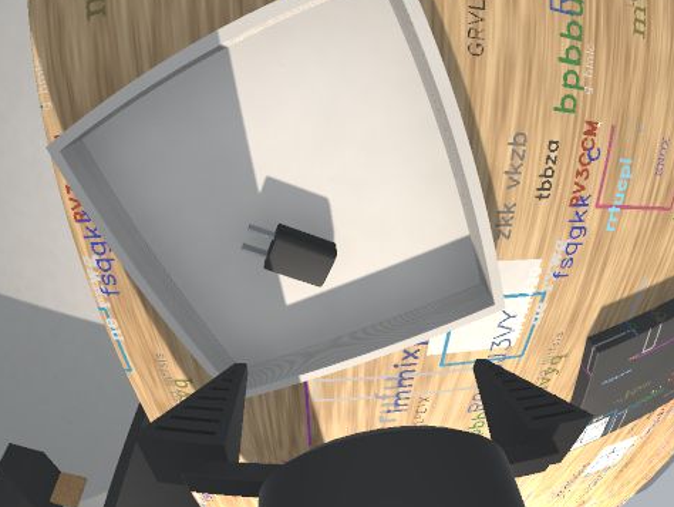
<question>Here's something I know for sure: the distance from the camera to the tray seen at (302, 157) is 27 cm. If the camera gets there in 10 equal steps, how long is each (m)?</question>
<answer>That comes to 0.027 m.</answer>
